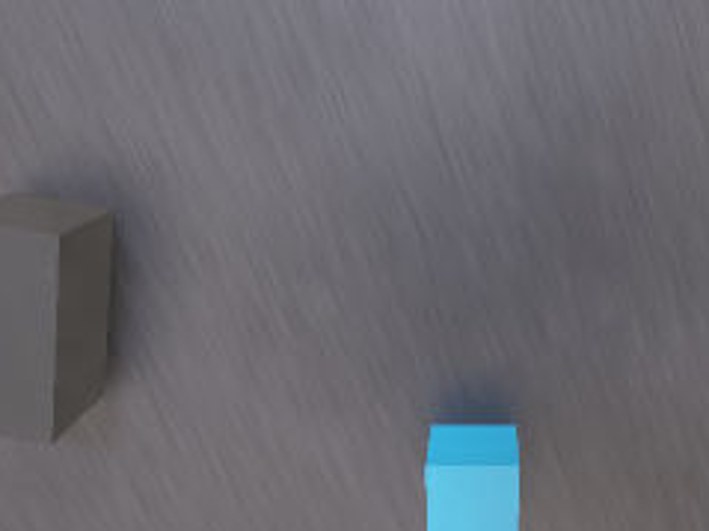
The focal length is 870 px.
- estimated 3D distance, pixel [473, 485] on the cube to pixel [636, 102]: 9 centimetres.
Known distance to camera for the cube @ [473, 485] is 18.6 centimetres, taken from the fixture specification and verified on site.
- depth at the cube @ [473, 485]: 18.6 centimetres.
